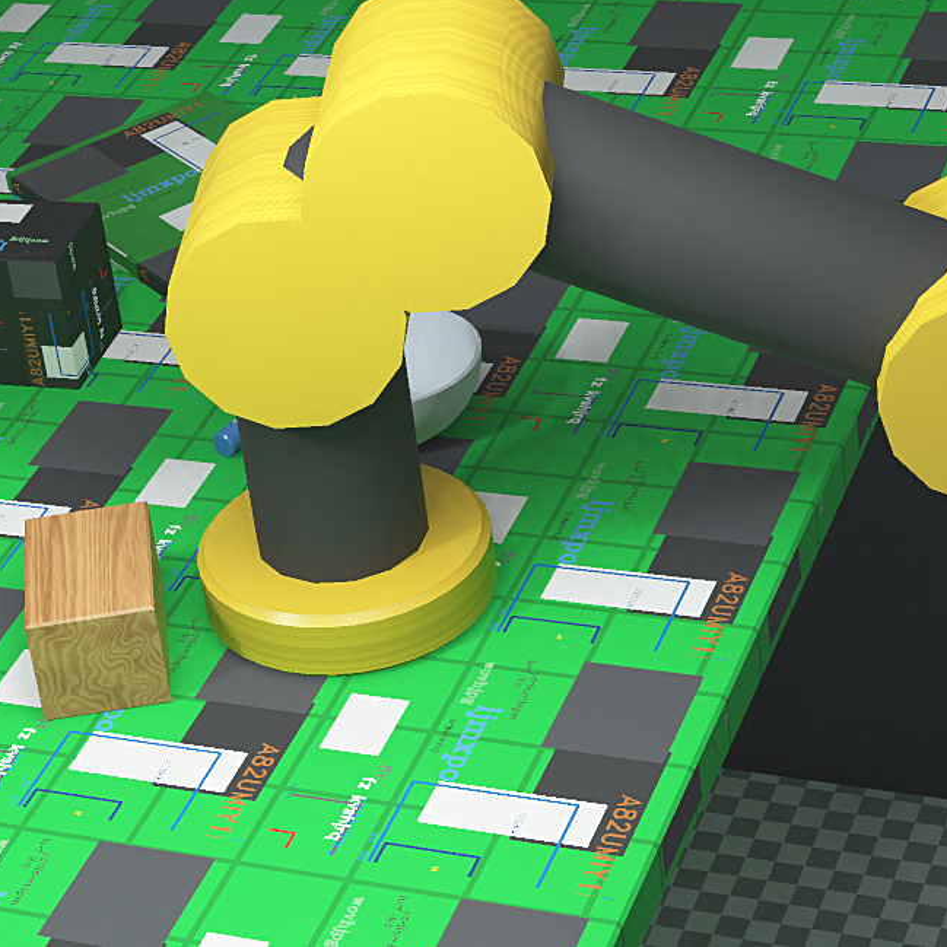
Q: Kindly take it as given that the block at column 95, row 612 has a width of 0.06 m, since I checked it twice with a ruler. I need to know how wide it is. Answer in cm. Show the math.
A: Actual span = 6.0 cm (as stated)
No estimate is needed, so the answer is 6.0 cm.
